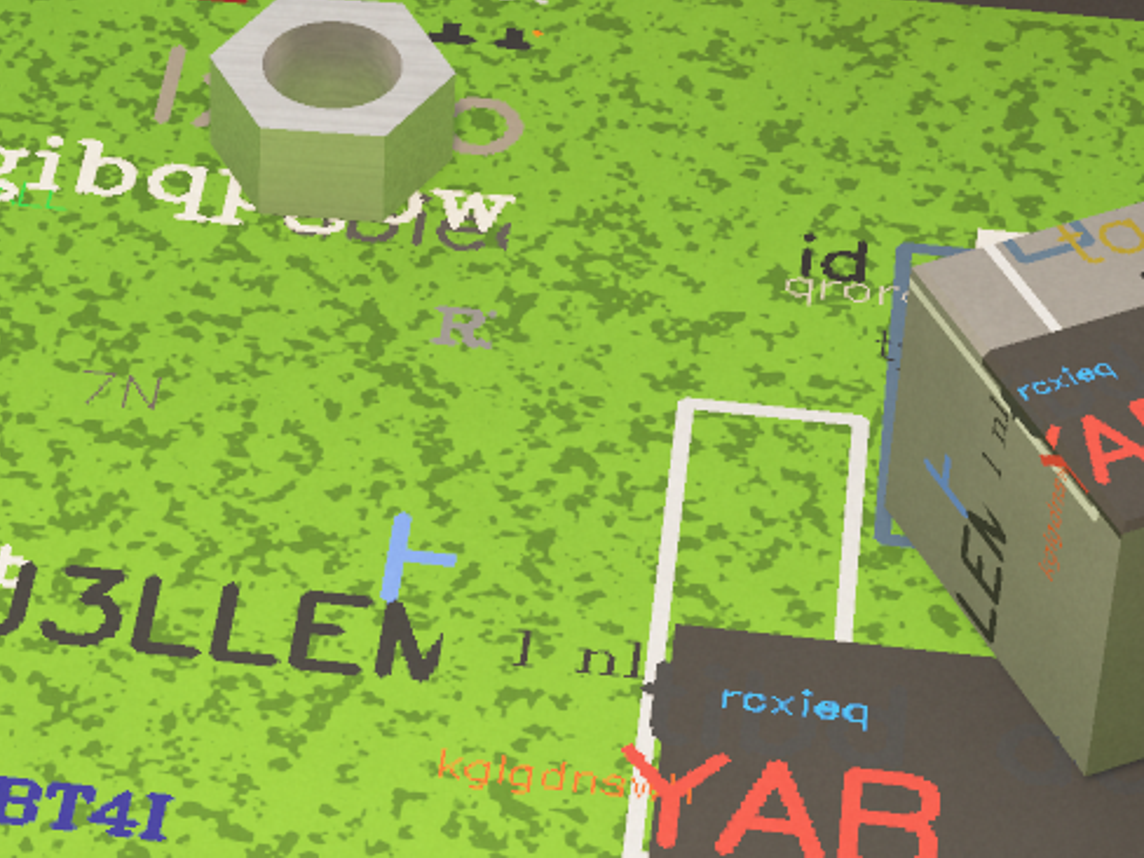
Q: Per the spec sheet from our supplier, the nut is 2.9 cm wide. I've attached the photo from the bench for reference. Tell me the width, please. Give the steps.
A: Real size = 2.9 cm (your figure)
There's nothing to calculate: the width is 2.9 cm.
